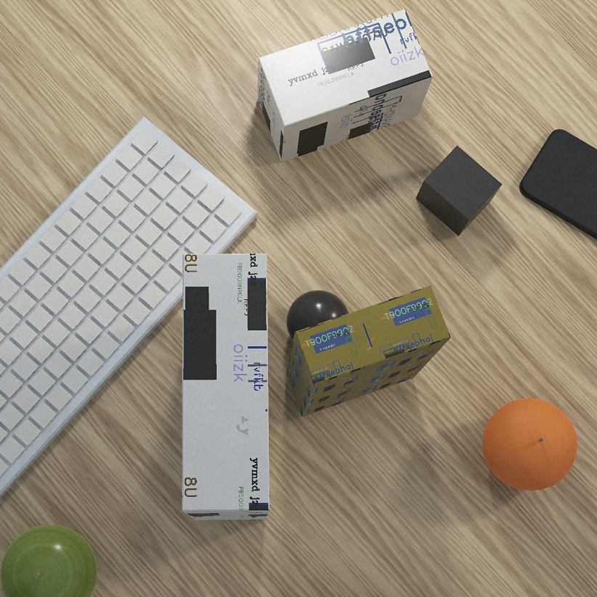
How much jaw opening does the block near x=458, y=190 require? Around 51 mm.
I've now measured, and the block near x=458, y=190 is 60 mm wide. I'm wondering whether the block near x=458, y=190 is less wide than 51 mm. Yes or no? No.
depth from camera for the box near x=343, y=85 Around 1055 mm.
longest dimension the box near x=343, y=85 Around 168 mm.
